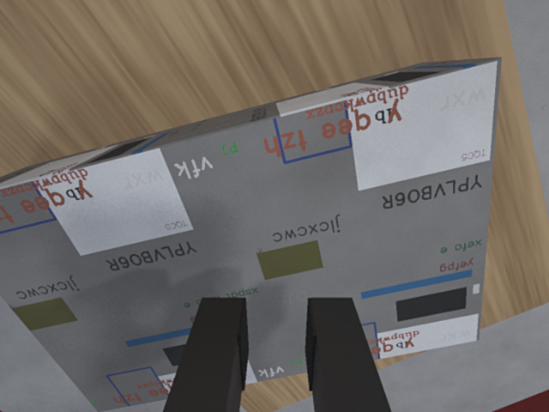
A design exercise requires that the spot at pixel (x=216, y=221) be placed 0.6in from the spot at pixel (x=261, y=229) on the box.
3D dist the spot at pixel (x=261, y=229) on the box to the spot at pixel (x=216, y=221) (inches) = 0.8
